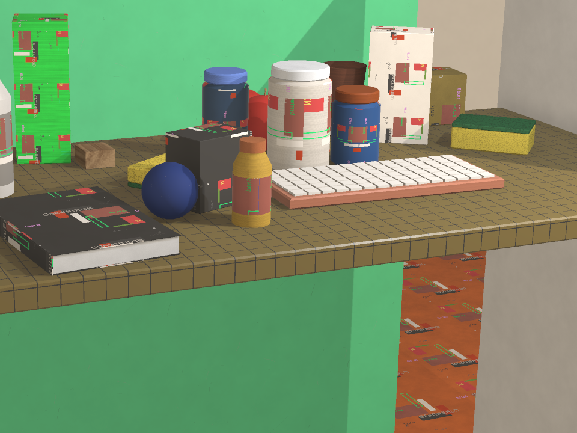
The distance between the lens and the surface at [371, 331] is 8.5 feet.
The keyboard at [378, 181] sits 5.4 feet from the camera.
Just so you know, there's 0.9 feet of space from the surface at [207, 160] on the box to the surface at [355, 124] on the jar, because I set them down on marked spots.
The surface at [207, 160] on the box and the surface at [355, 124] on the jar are 0.9 feet apart.
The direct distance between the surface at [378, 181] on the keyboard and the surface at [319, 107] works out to 0.4 feet.
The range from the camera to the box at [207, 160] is 4.9 feet.
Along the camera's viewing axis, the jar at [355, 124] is 5.5 feet out.
